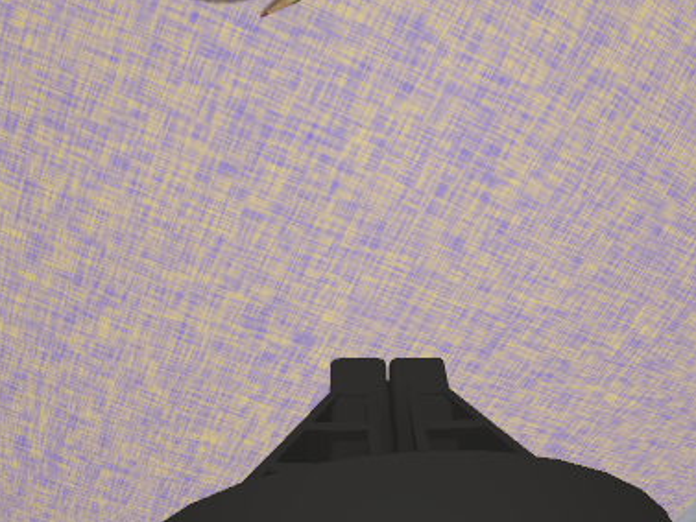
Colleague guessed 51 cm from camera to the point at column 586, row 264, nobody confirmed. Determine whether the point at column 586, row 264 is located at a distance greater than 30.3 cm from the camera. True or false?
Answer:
true
